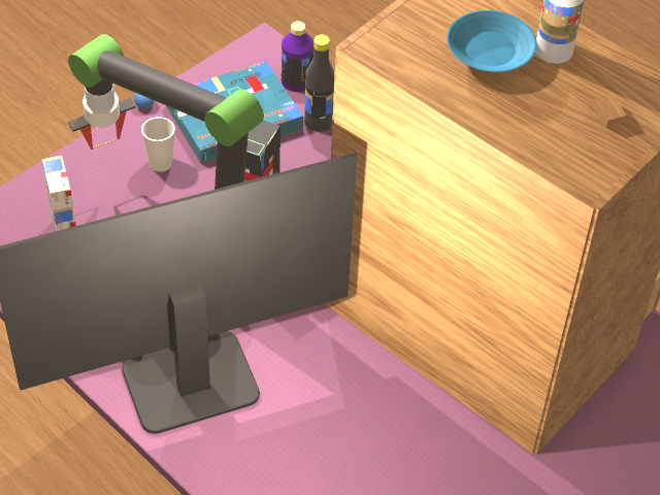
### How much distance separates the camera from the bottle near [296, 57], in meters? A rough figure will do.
3.2

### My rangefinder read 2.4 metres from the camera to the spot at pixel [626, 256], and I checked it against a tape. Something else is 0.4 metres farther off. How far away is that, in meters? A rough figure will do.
2.8

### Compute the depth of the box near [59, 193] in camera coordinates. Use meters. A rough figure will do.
2.8

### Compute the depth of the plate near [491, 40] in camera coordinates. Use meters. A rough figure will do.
2.4

